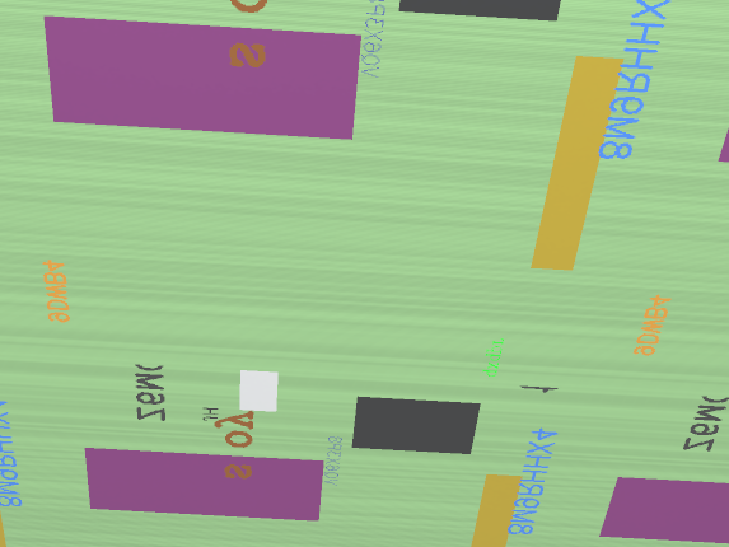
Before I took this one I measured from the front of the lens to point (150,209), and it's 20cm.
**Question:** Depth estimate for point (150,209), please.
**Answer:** 20cm.

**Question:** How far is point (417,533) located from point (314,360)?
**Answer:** 4.7cm.

